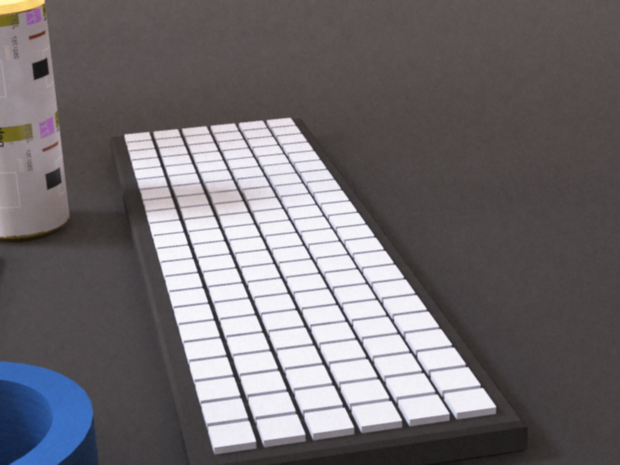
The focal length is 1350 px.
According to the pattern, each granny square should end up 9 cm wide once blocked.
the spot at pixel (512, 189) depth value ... 80 cm
